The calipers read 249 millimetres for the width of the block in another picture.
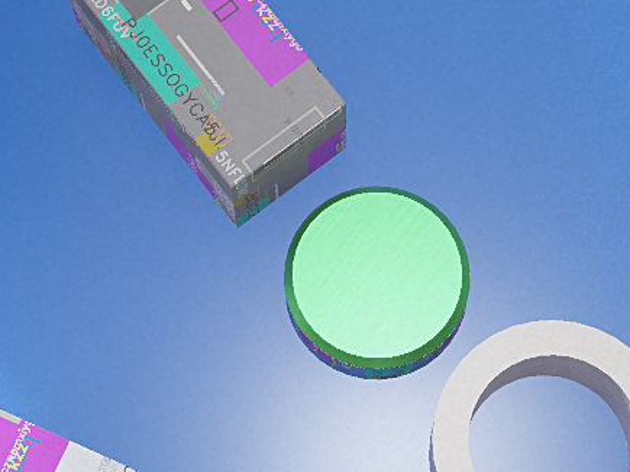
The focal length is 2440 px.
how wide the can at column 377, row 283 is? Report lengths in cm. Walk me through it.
Depth ≈ 110.8 cm
Edge pixels: (284, 283), (469, 283)
Size in the image = 469 − 284 = 185 px
Actual size = depth × size in the image / focal length = 110.8 × 185 / 2440 = 8.4 cm
